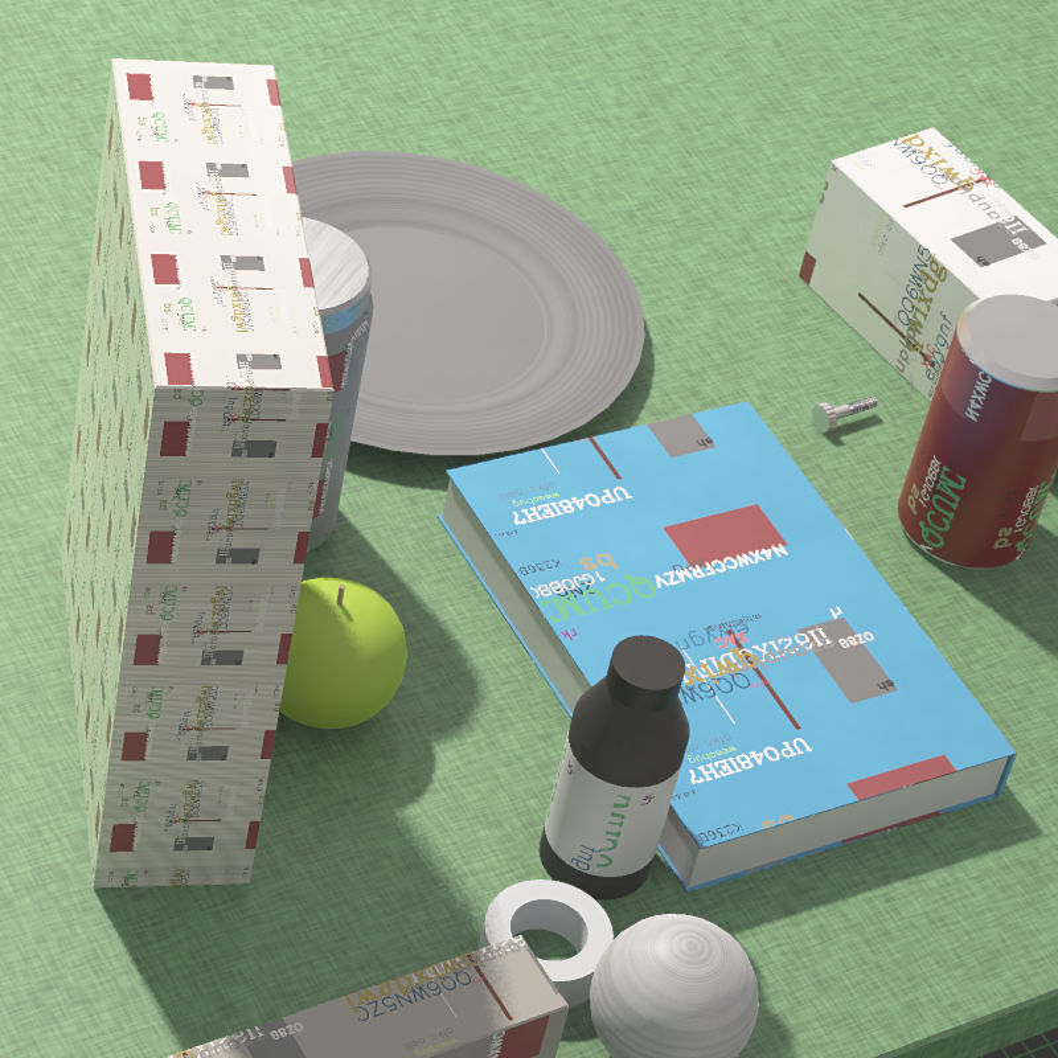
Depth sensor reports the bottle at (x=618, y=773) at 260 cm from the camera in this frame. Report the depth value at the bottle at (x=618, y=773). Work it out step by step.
Distance from the camera = 260.0 cm (given)
There's nothing to calculate: the depth is 260.0 cm.
